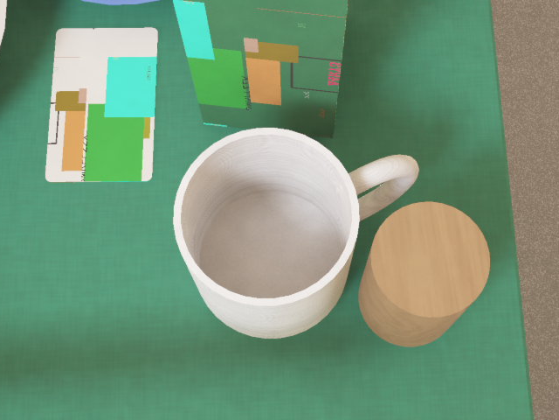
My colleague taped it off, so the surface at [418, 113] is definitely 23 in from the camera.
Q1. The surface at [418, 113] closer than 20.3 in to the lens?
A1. no

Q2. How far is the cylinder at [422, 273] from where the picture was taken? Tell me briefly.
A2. That's 17.9 in.

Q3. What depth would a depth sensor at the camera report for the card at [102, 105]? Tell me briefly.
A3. It's 23.2 in away.

